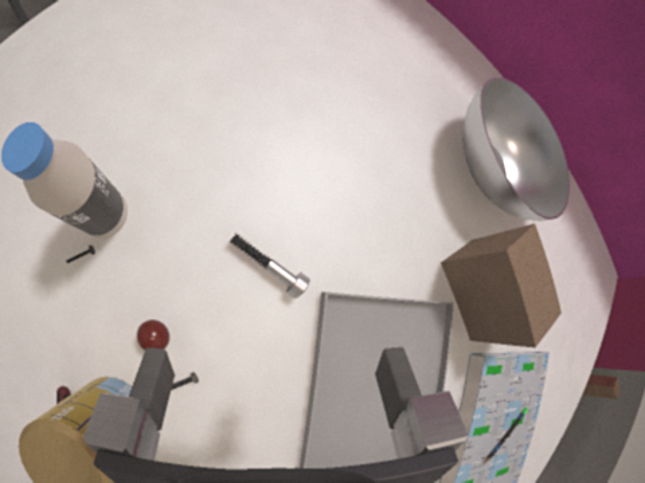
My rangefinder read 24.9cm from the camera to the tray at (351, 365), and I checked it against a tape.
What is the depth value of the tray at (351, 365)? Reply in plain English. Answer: In camera coordinates, the tray at (351, 365) has a depth of 24.9cm.
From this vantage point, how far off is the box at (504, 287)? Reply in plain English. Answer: The camera sees the box at (504, 287) at a depth of 23.1cm.
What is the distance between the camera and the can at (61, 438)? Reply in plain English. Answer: Relative to the camera, the can at (61, 438) sits at a depth of 9.2cm.
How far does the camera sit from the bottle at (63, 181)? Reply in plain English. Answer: The depth at the bottle at (63, 181) is 11.7cm.
